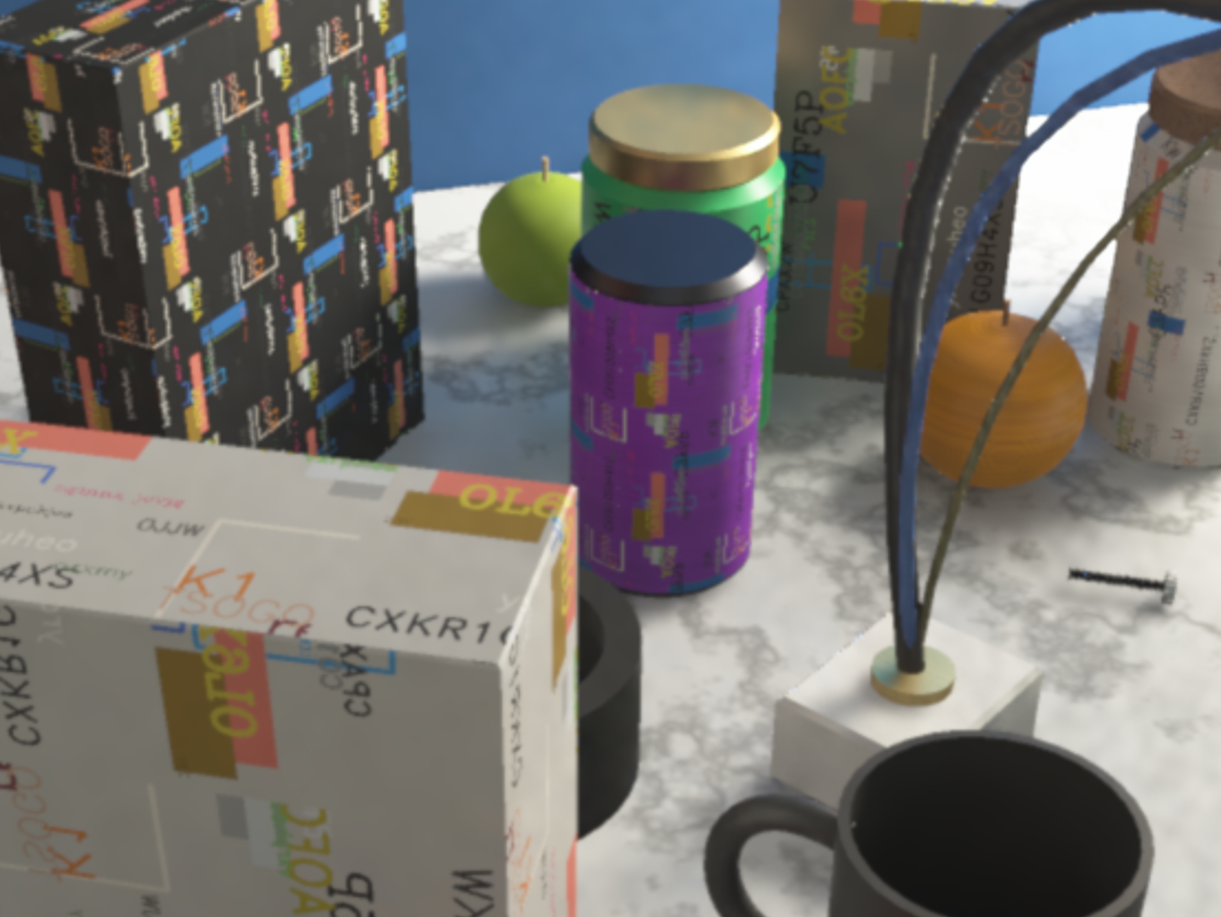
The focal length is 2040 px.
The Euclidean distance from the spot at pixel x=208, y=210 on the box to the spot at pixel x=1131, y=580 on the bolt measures 34.2cm.
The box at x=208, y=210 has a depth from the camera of 65.6cm.
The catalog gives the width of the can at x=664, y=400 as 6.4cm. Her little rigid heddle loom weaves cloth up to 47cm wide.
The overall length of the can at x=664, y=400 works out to 13.2cm.
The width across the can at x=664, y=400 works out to 6.4cm.
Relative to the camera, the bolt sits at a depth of 71.9cm.
